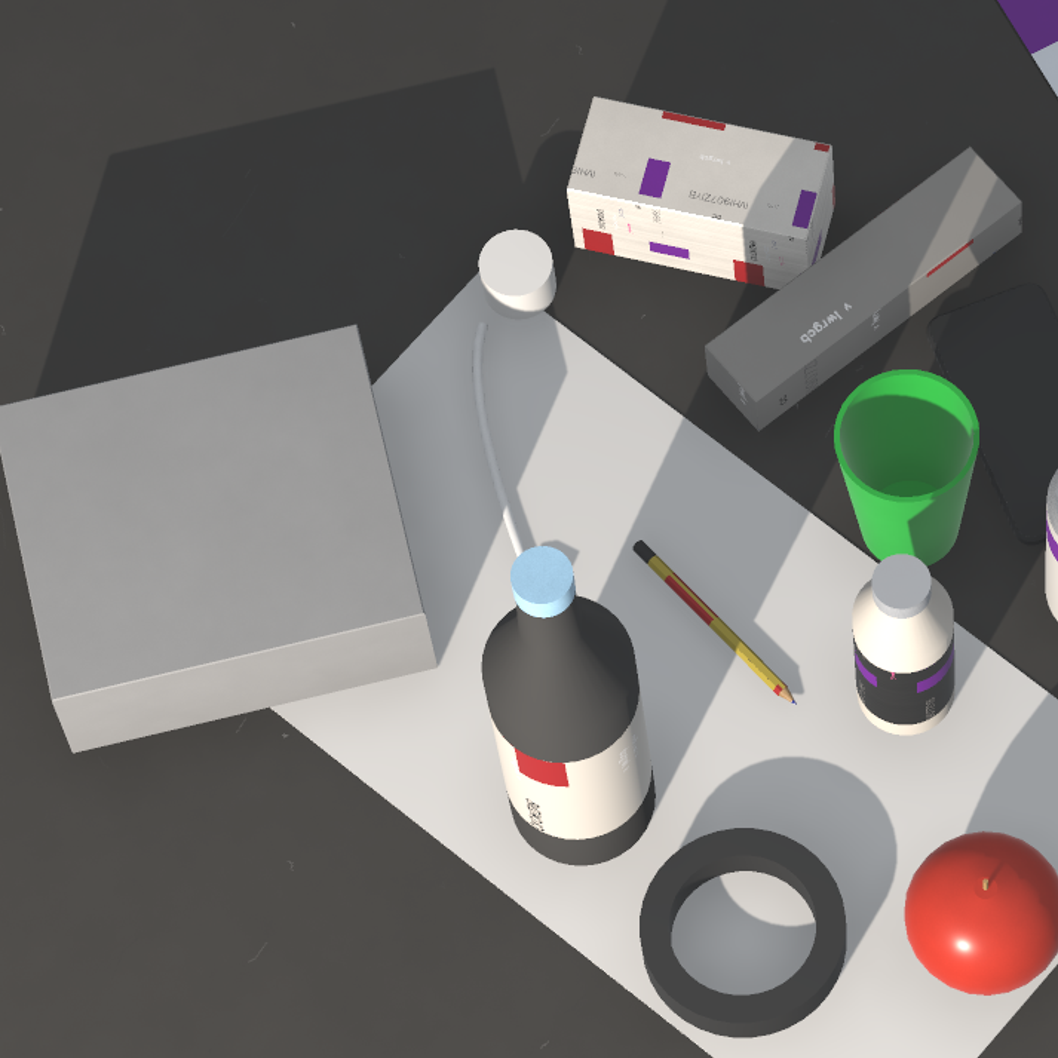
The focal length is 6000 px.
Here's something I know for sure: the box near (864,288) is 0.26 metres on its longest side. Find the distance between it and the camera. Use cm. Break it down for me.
Physical size = 26.0 cm, as given
Opposite edges: (724, 394), (1004, 183)
Size in the image = √((1004 - 724)² + (394 - 183)²) = 351 px
Distance from the camera = focal length · physical size / size in the image = 6000 · 26.0 / 351 = 444.4 cm
